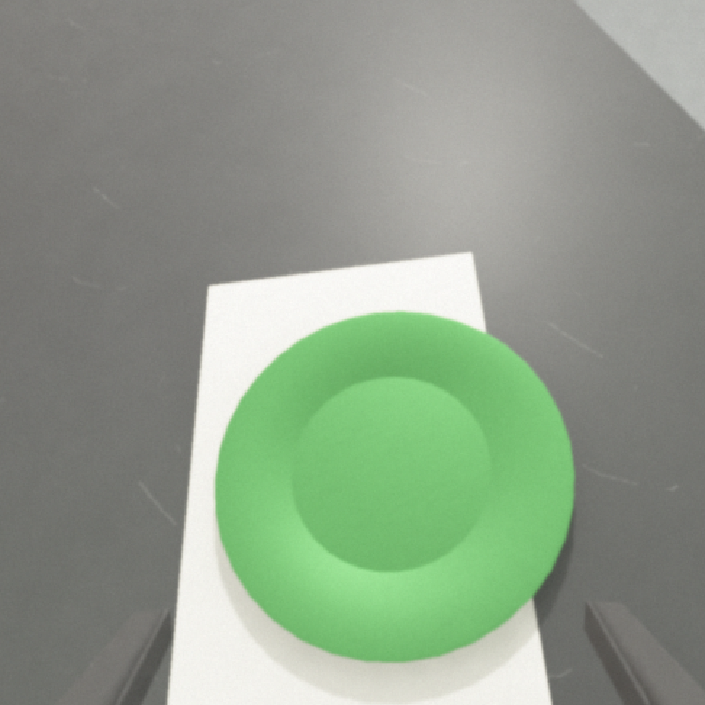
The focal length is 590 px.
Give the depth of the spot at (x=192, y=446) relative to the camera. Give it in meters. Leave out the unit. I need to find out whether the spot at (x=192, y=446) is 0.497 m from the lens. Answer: 0.429
